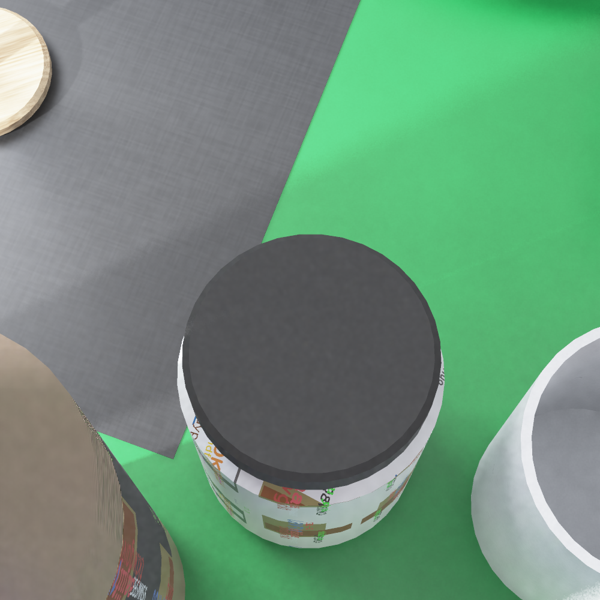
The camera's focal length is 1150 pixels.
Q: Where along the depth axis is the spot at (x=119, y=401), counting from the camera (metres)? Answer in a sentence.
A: I'd estimate 0.419 m.
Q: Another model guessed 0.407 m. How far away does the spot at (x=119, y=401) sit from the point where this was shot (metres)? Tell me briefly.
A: 0.419 m, roughly.
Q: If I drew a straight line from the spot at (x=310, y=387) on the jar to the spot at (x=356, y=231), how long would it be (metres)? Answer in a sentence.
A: I'd say 0.148 m.
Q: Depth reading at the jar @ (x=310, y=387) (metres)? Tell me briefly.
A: Looks like 0.304 m.
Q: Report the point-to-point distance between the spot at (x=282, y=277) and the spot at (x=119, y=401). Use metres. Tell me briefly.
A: Around 0.128 m, point to point.
